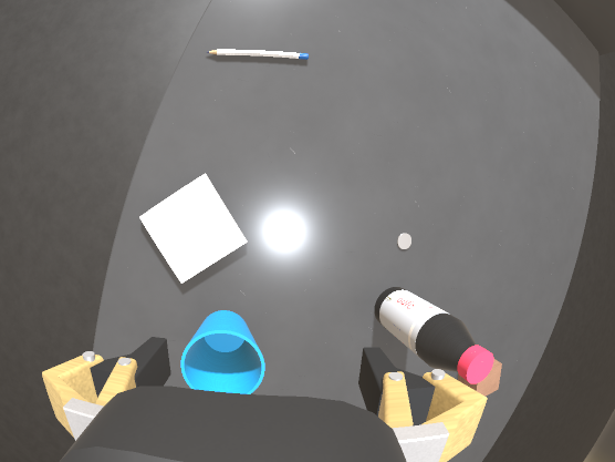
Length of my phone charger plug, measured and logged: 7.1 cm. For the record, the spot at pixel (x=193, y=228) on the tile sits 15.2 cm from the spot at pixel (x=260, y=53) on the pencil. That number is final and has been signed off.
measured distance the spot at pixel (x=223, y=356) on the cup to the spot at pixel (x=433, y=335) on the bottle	16.7 cm
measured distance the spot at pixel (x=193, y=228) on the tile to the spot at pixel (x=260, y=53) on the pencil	15.2 cm
